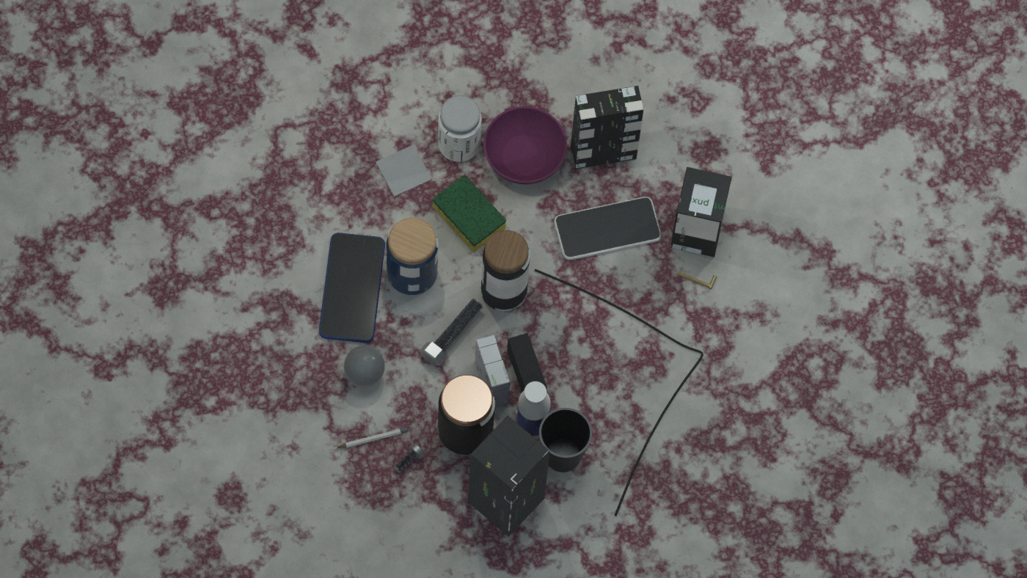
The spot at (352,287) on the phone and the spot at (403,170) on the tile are 0.6 feet apart.
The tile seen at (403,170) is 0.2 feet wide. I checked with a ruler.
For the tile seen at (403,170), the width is 0.2 feet.
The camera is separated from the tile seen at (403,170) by 18.1 feet.
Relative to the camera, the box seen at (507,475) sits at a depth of 16.8 feet.
